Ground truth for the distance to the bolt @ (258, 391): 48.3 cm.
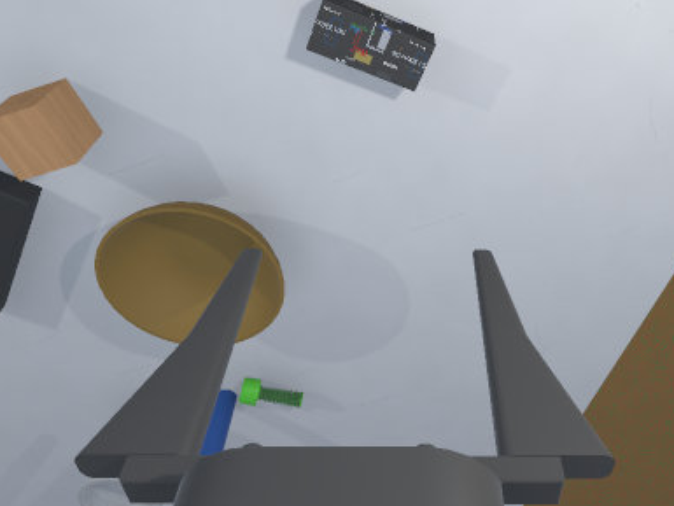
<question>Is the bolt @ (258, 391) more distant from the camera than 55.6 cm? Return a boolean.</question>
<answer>false</answer>
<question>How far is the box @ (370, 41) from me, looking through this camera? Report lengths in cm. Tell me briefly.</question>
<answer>Measured from the camera, the box @ (370, 41) is 29.7 cm away.</answer>
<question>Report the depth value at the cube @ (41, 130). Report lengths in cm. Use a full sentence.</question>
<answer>In camera coordinates, the cube @ (41, 130) has a depth of 32.9 cm.</answer>
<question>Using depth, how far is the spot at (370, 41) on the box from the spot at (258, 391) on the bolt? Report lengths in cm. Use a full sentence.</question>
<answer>From the spot at (370, 41) on the box to the spot at (258, 391) on the bolt it is 29.1 cm.</answer>
